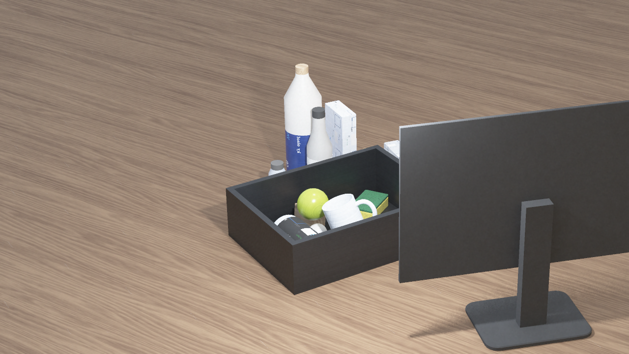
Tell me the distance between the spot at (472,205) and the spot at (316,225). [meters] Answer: 0.53
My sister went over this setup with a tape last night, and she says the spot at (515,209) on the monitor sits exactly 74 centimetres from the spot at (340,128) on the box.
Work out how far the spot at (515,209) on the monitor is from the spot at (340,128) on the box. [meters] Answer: 0.74
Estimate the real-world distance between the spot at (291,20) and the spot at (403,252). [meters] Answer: 1.81
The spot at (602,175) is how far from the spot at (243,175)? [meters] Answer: 1.03
